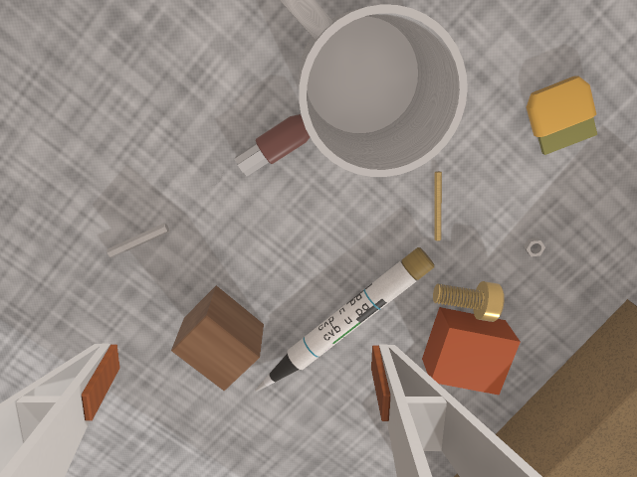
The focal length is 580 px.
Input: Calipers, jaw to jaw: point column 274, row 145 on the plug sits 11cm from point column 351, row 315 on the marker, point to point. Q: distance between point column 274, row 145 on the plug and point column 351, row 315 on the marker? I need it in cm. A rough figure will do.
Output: 11cm
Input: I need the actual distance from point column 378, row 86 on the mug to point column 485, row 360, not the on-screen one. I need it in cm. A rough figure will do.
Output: I get 17cm.
